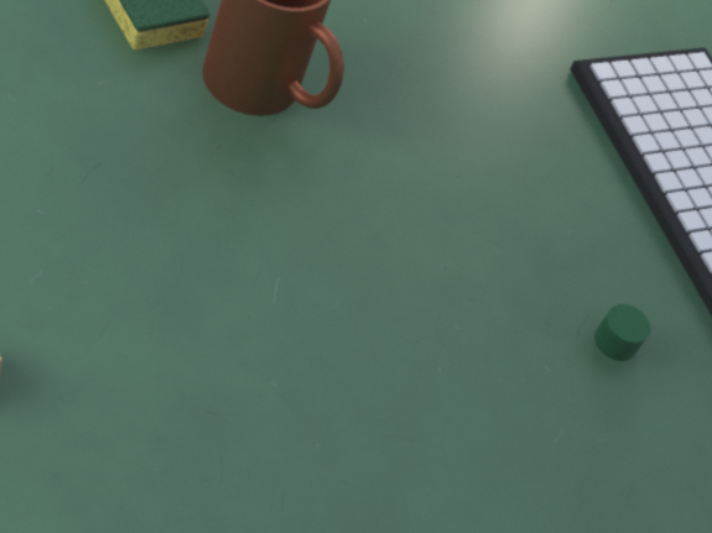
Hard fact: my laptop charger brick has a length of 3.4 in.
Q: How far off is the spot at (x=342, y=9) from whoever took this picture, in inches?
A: 48
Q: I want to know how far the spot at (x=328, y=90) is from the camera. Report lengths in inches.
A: 43
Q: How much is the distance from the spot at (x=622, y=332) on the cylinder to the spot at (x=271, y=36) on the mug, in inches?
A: 12
